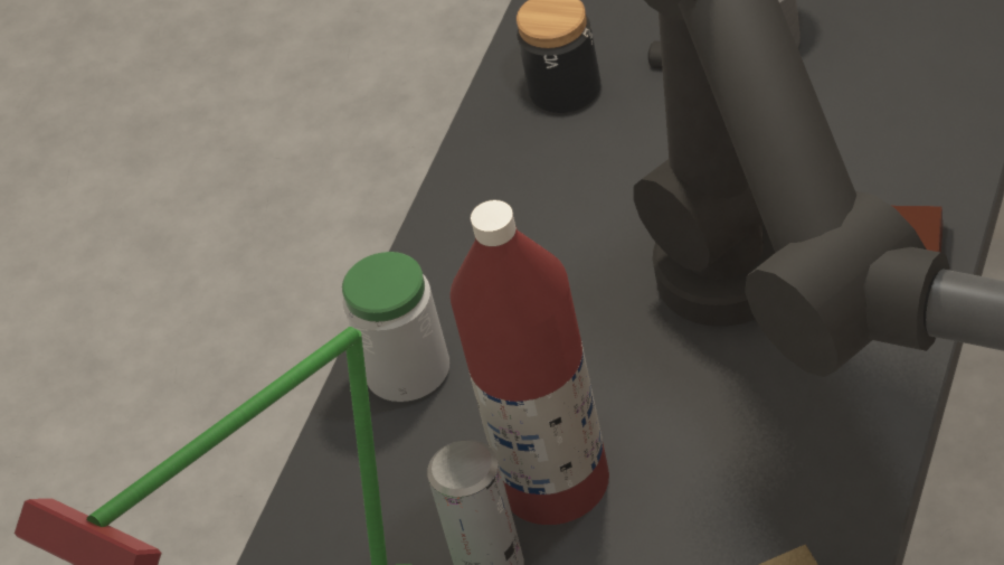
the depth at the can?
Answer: About 6.2 feet.
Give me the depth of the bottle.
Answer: About 6.1 feet.
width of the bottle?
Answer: About 0.3 feet.
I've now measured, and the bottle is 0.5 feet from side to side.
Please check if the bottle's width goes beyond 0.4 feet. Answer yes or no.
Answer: Yes.
